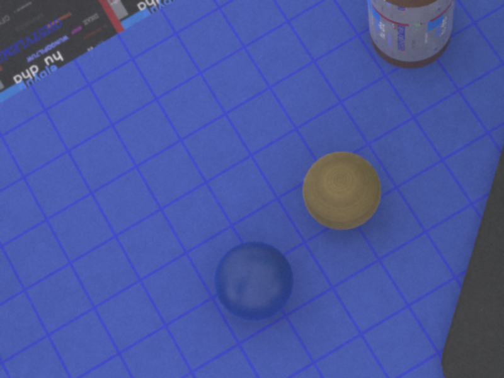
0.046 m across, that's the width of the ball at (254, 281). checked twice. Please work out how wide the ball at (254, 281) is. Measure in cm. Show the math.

True size ≈ 4.6 cm (your figure)
There's nothing to calculate: the width is 4.6 cm.
